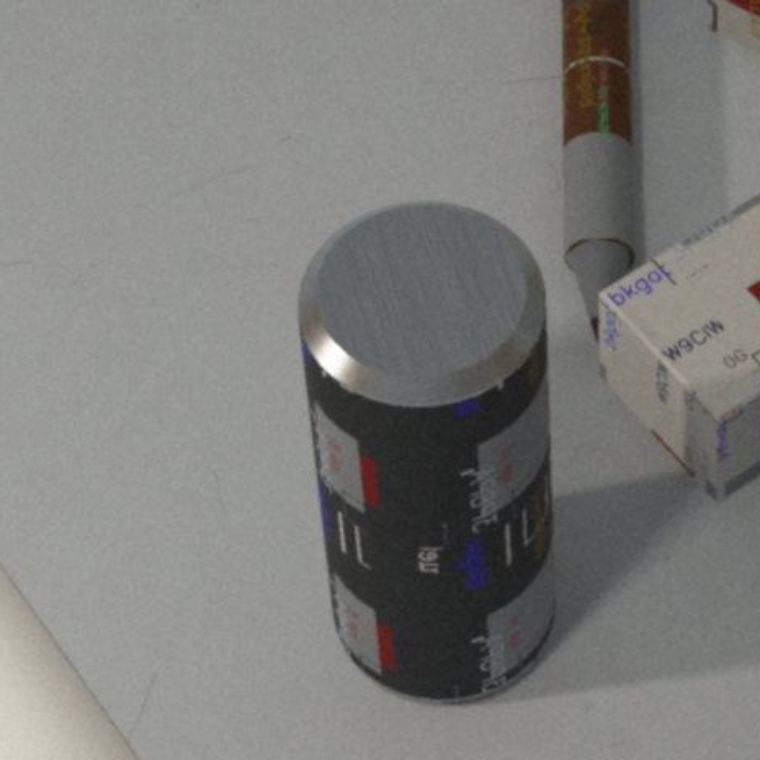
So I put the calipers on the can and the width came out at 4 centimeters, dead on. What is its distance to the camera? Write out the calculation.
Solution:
Actual span ~ 4.0 cm (your figure)
Endpoints: (314, 454), (549, 447)
Span in pixels = sqrt((549 - 314)**2 + (454 - 447)**2) = 235 px
Focal length ~ 4210 px
Distance from the camera = focal length * actual span / span in pixels = 4210 * 4.0 / 235 = 71.7 cm
